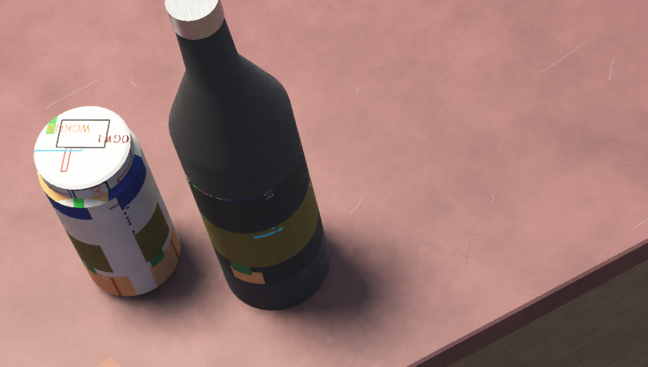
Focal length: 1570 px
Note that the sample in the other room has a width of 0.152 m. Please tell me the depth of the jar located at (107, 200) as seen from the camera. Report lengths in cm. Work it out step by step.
Actual size ≈ 6.7 cm
Endpoints: (62, 224), (153, 178)
Size in the image = sqrt((153 - 62)^2 + (224 - 178)^2) = 102 px
Distance from the camera = focal length * actual size / size in the image = 1570 * 6.7 / 102 = 103.1 cm
